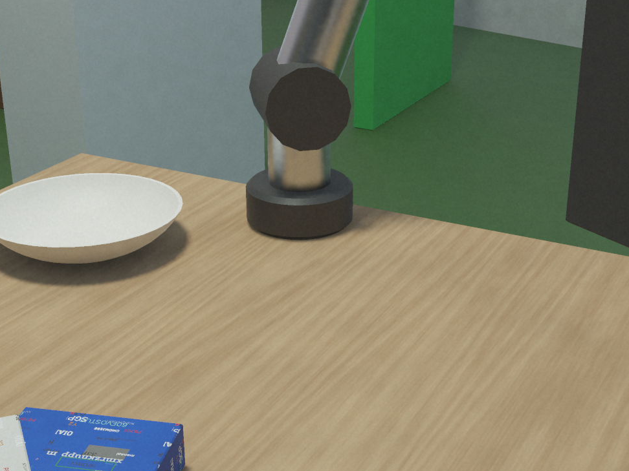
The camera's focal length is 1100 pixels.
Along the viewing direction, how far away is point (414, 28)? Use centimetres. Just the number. 343.7
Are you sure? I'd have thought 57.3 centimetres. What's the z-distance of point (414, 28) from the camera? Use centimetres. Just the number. 343.7
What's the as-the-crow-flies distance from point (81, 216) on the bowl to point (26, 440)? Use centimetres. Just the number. 35.8
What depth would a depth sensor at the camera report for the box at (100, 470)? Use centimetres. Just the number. 54.4
